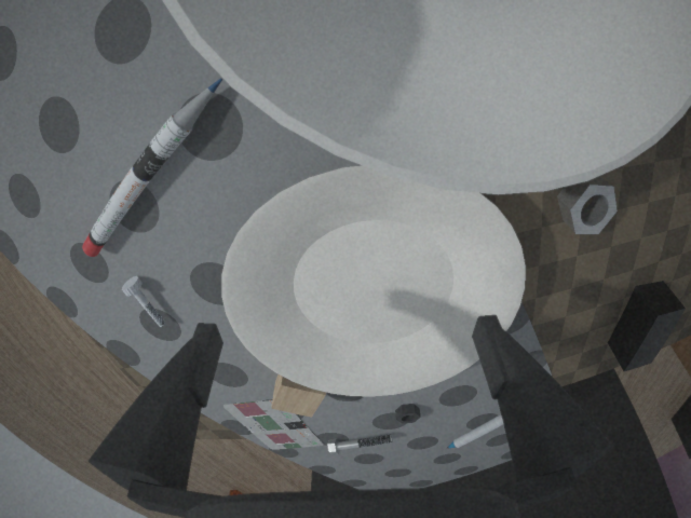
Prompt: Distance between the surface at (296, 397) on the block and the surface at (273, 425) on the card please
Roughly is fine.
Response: 4in.

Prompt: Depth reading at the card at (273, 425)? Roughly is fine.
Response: 10in.

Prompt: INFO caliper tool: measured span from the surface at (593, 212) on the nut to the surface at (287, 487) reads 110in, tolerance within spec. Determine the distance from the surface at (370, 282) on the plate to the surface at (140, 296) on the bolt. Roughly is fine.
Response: 5in.

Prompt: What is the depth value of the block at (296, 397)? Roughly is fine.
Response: 9in.

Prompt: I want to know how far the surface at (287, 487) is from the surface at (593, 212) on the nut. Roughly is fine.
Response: 110in.

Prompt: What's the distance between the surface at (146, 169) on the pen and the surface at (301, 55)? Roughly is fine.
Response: 4in.

